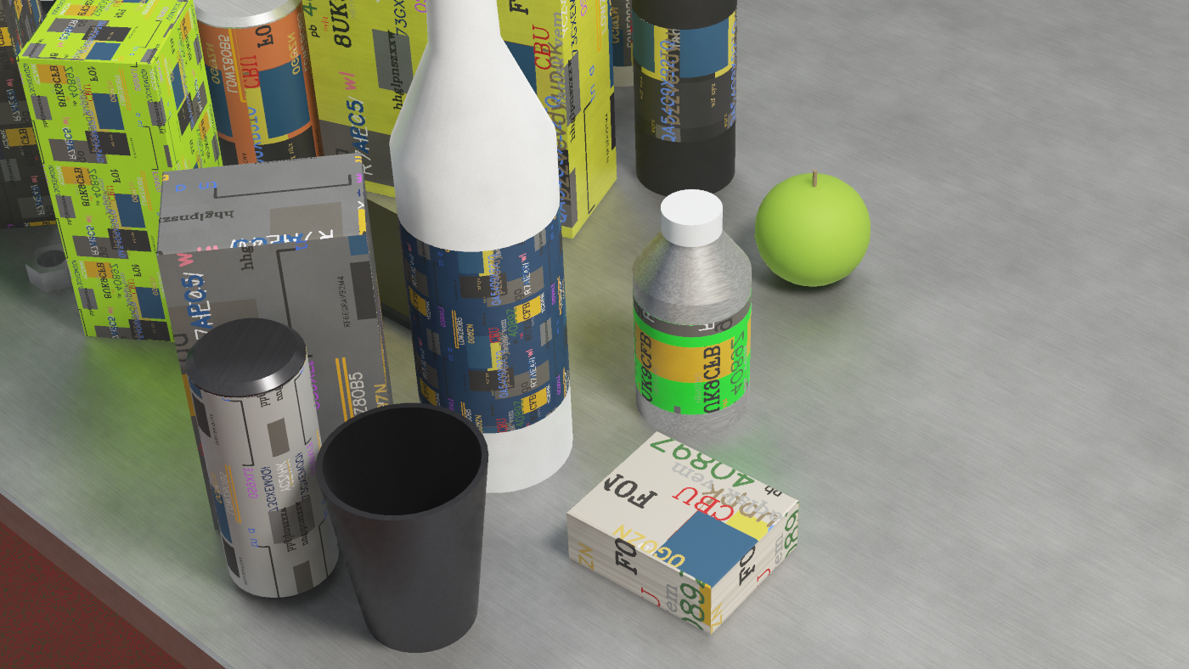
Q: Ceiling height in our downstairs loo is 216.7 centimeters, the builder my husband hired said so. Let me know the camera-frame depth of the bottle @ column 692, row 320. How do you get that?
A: Physical span ≈ 5.8 cm
Edge pixels: (633, 312), (750, 312)
Apparent span = 750 − 633 = 117 px
Focal length ≈ 2010 px
Depth = focal length × physical span / apparent span = 2010 × 5.8 / 117 = 99.6 cm
